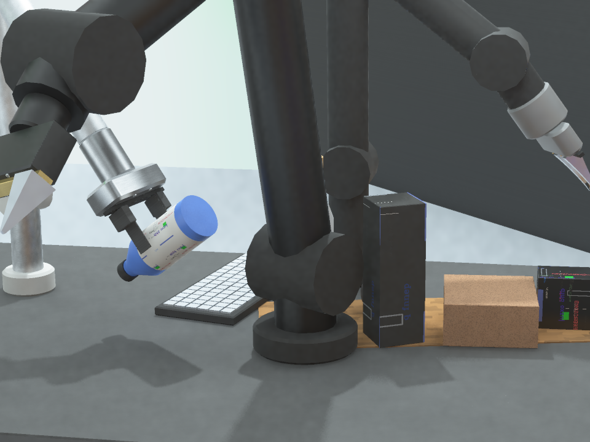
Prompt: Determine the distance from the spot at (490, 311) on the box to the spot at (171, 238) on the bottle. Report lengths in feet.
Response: 1.5 feet

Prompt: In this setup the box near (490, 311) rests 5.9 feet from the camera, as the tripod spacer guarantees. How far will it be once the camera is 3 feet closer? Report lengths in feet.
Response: 2.9 feet

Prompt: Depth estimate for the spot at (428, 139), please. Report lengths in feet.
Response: 19.6 feet

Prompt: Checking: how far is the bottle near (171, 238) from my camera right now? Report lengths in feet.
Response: 5.9 feet

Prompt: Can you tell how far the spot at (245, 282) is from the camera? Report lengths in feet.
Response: 6.7 feet

